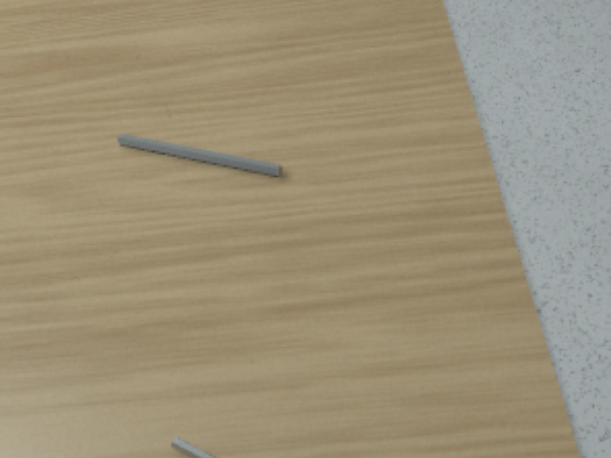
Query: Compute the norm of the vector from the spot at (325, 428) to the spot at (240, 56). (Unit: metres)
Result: around 0.218 meters
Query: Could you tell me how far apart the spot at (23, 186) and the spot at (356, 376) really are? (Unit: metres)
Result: around 0.176 meters
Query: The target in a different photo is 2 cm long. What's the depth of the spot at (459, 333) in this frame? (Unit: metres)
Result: around 0.258 meters
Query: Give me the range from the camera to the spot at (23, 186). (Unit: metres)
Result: around 0.34 meters
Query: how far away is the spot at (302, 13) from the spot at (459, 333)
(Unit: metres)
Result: around 0.225 meters
